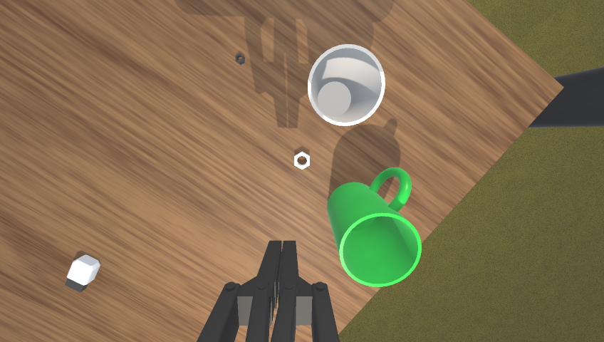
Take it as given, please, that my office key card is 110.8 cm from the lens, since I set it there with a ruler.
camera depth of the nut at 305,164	26 cm
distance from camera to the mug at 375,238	24.9 cm
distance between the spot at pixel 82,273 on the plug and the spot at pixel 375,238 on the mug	39.9 cm
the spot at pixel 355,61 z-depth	19 cm
